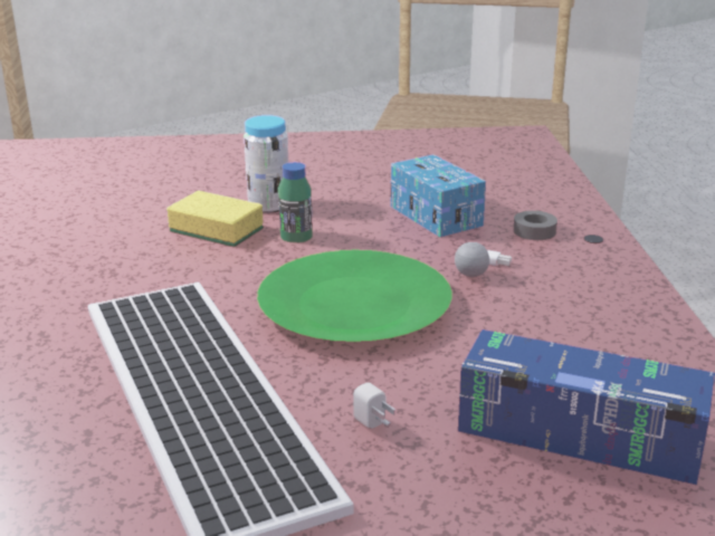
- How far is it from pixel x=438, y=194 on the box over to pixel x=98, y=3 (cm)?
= 252.7
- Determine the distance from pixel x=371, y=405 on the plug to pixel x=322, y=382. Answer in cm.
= 9.8
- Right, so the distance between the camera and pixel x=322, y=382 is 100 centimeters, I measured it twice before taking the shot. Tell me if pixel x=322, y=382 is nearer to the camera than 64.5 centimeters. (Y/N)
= N
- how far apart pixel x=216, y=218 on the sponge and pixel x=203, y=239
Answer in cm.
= 4.2
